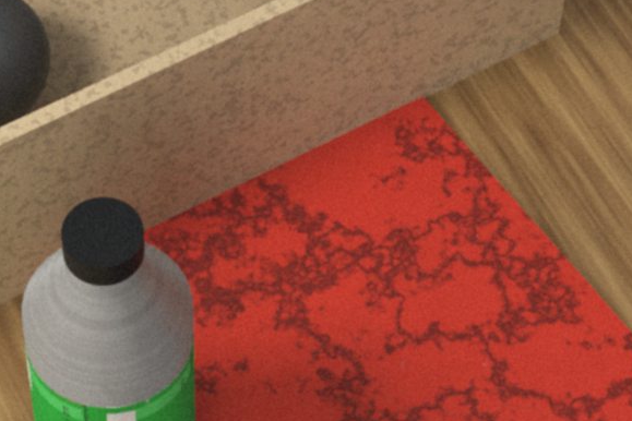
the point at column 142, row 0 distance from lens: 126 cm
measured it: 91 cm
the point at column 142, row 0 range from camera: 91 cm
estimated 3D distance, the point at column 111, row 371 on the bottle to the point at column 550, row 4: 24 cm
